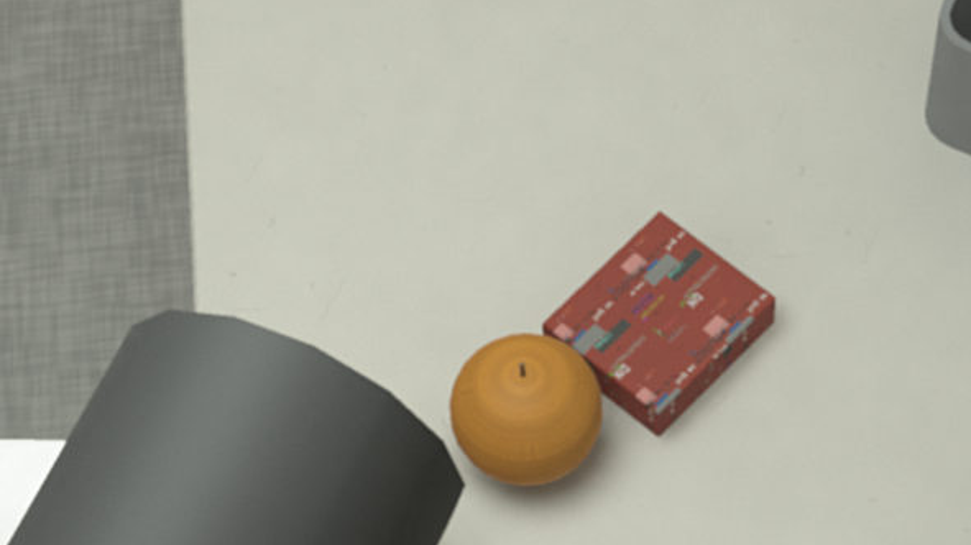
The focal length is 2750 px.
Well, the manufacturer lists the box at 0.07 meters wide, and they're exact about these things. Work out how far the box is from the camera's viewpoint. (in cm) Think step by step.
Actual size ≈ 7.0 cm (from the question)
Opposite edges: (598, 382), (722, 258)
Apparent size = √((722 − 598)² + (382 − 258)²) = 175 px
Distance from the camera = focal length × actual size ÷ apparent size = 2750 × 7.0 ÷ 175 = 110.0 cm
